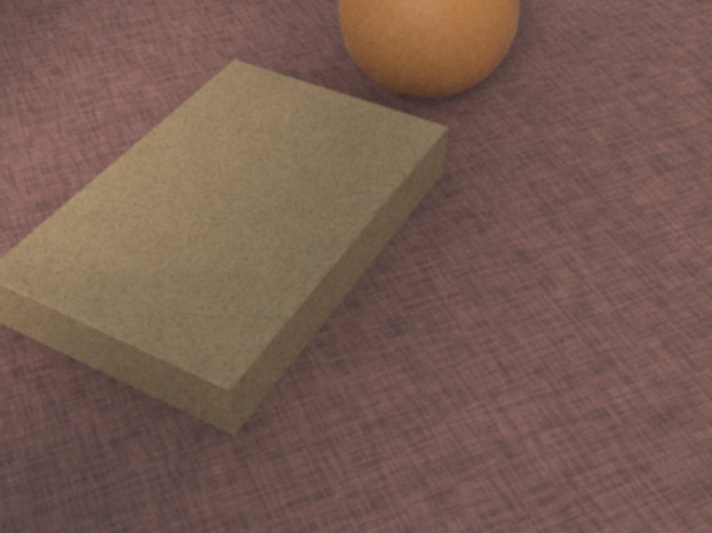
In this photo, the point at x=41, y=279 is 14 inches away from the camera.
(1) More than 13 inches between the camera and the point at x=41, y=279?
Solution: Yes.
